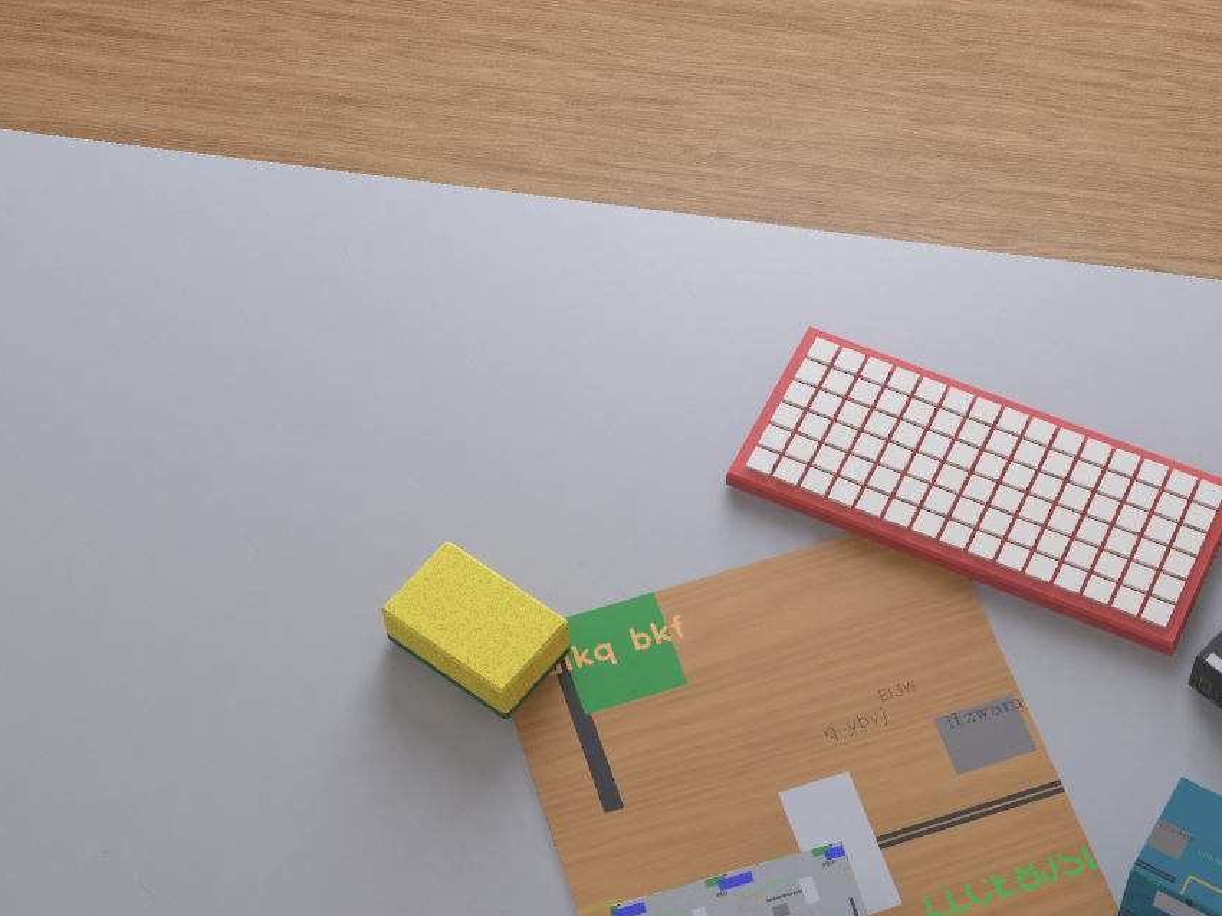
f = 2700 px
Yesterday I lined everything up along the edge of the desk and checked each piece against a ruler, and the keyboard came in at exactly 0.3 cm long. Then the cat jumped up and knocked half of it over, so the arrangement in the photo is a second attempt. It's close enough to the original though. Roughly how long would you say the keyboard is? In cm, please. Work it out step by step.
0.3 cm can't be right, so I'll go by the picture.
Distance ≈ 170.4 cm
Edges: (768, 401), (1208, 571)
Span in the image = √((1208 - 768)² + (571 - 401)²) = 472 px
Actual span = distance · span in the image / focal length = 170.4 · 472 / 2700 = 29.8 cm
